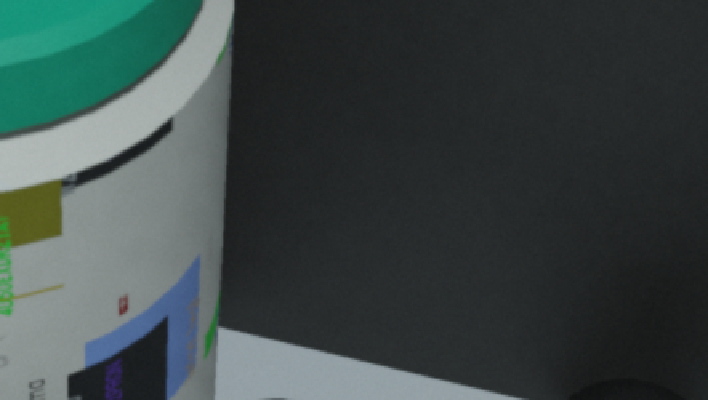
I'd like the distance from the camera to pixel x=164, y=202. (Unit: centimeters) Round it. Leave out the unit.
31

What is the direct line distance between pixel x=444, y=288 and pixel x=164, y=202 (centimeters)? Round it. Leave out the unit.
10

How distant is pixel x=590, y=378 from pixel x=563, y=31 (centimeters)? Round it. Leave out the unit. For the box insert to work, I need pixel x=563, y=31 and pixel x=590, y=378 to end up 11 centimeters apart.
8

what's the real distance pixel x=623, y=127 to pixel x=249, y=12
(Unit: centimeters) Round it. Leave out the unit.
6

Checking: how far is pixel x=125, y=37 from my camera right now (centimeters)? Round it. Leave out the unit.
28

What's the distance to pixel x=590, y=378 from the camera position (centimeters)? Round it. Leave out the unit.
41

